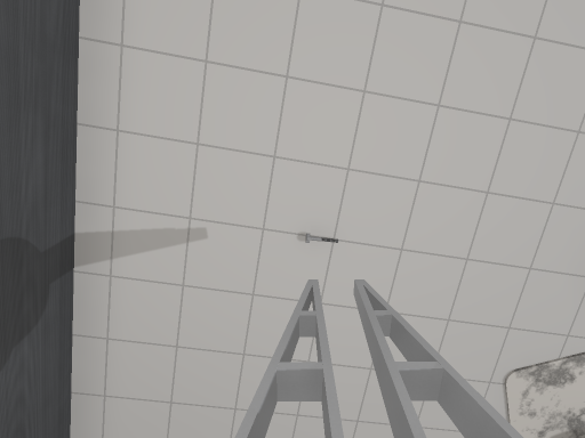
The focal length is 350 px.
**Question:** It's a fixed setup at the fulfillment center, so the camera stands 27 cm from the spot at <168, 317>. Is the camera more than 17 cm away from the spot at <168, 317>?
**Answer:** Yep

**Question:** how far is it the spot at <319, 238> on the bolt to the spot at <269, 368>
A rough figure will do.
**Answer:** 15 cm

